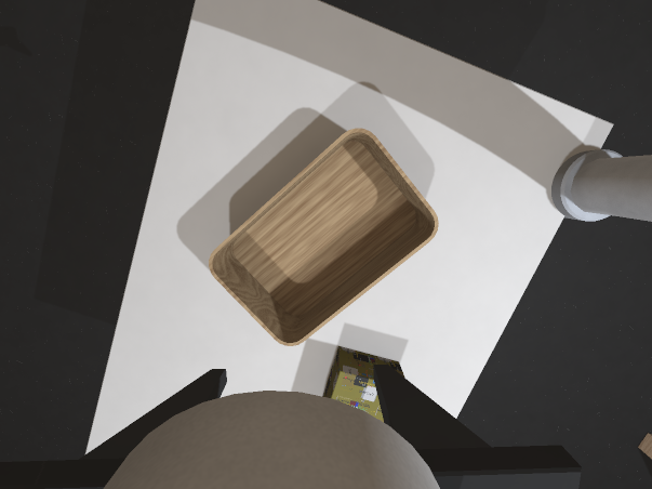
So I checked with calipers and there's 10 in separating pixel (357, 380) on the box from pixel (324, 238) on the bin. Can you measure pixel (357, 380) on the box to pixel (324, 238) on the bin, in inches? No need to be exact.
10
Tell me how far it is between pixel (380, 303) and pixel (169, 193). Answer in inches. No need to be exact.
17
